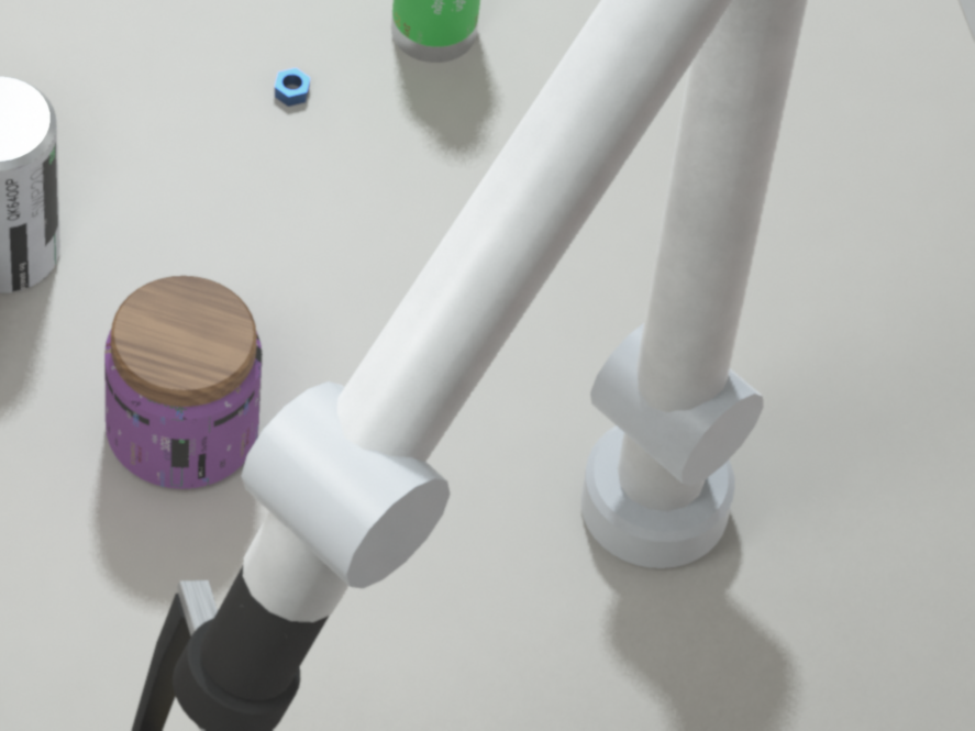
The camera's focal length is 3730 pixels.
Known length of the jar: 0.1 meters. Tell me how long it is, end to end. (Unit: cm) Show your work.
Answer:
Actual span = 10.0 cm (given)
There's nothing to calculate: the length is 10.0 cm.
